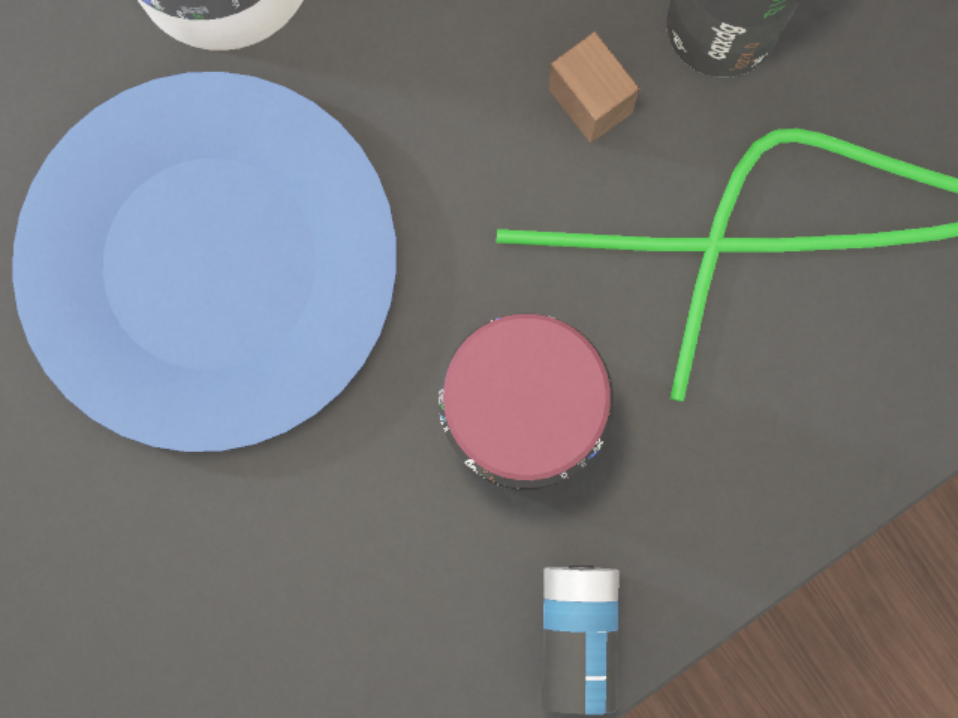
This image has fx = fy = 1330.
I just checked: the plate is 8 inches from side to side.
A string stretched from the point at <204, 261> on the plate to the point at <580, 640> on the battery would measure 11 inches.
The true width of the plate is 8 inches.
